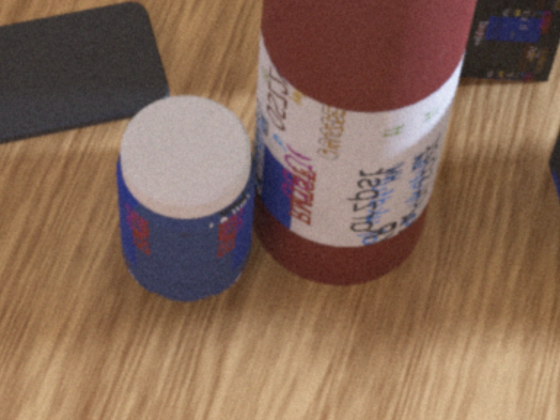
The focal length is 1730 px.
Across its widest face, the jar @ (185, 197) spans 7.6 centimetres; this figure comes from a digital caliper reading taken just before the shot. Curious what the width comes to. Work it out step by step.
Actual size = 7.6 cm (as stated)
There's nothing to calculate: the width is 7.6 cm.
